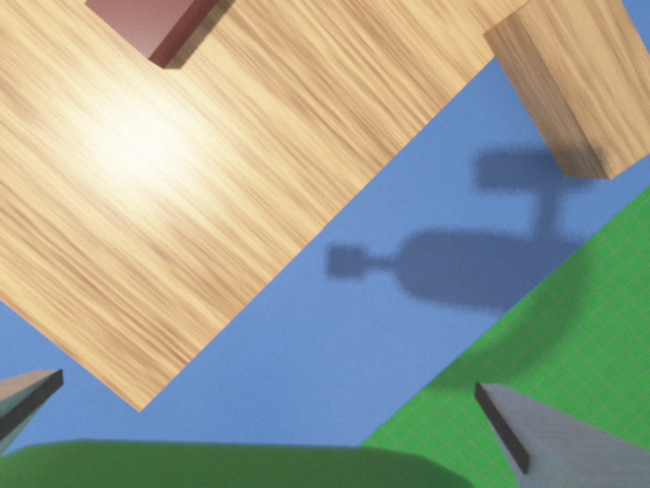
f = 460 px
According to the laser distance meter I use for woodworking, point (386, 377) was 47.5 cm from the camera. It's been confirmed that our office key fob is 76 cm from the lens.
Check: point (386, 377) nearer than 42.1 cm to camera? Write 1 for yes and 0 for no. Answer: 0
